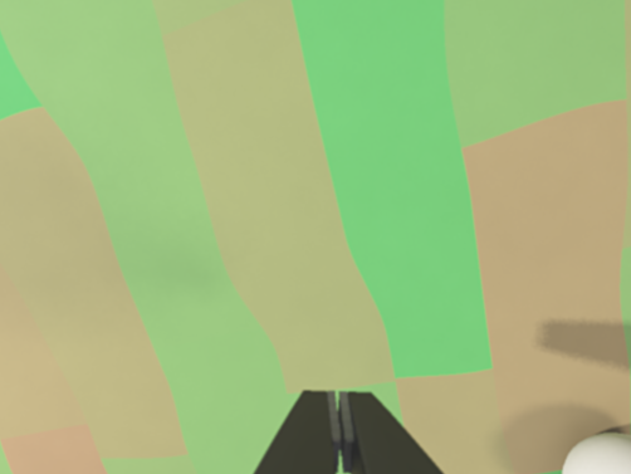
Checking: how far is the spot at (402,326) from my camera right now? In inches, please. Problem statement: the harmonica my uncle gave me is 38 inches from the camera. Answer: roughly 6 inches
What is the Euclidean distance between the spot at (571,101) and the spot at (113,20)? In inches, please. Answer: roughly 5.2 inches
